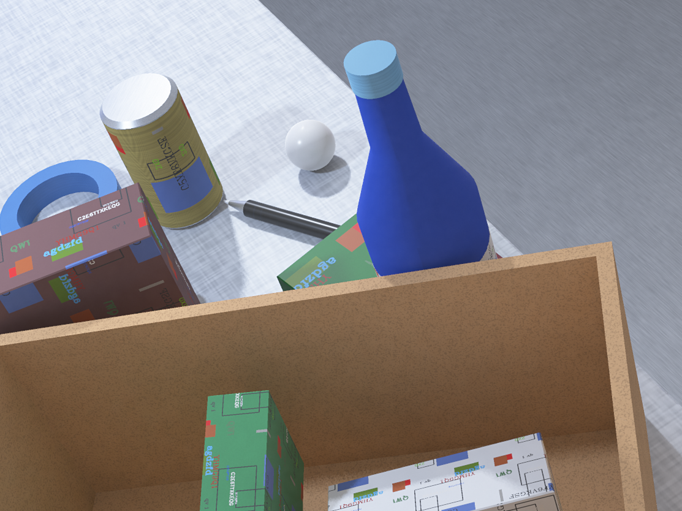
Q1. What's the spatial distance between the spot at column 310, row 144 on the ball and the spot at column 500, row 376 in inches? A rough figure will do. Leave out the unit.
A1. 13

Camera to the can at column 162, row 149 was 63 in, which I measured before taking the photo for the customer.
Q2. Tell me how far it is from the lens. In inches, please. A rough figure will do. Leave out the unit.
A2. 63

